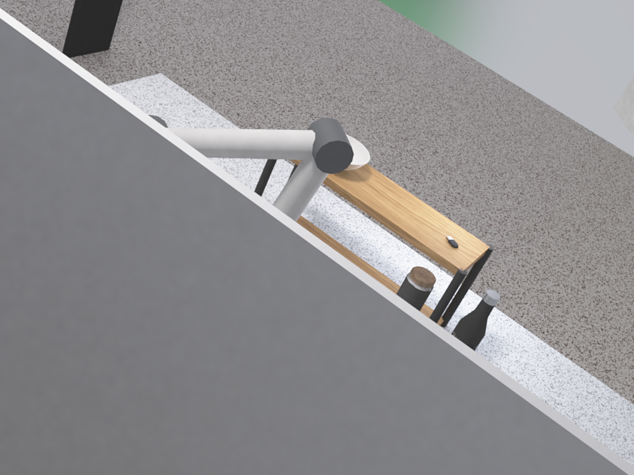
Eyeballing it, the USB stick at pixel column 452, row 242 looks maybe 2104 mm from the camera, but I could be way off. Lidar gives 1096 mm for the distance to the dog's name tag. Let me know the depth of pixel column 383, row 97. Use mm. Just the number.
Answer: 5078
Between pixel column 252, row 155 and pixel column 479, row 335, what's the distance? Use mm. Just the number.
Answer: 591
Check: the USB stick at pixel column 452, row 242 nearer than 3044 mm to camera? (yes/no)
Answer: Yes.
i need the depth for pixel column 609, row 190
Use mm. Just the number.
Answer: 5251
